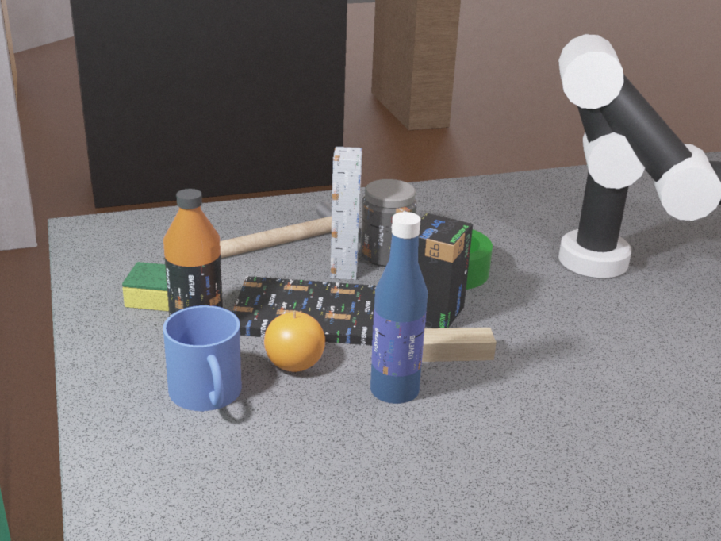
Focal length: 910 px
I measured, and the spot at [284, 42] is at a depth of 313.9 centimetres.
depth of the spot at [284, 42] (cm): 313.9
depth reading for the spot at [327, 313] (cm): 129.6
